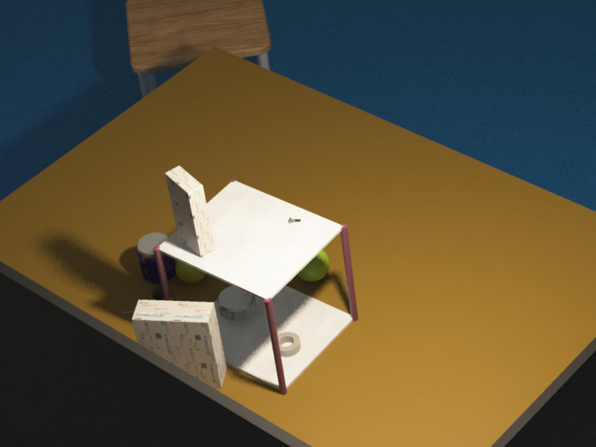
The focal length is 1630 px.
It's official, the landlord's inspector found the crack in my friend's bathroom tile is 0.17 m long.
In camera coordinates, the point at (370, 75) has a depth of 5.6 m.
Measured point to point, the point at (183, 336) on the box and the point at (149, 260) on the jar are 0.4 m apart.
